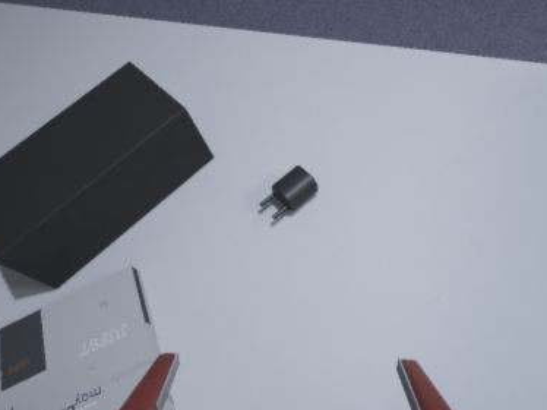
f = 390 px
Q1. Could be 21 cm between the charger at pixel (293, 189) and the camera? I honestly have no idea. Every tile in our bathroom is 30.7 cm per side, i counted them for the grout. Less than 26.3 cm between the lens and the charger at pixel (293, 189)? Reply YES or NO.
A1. NO.

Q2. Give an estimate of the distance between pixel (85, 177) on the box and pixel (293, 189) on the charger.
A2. Measured in 3D, the distance from pixel (85, 177) on the box to pixel (293, 189) on the charger is 18 cm.

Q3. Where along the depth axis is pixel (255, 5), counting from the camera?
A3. The range from the camera to pixel (255, 5) is 207 cm.

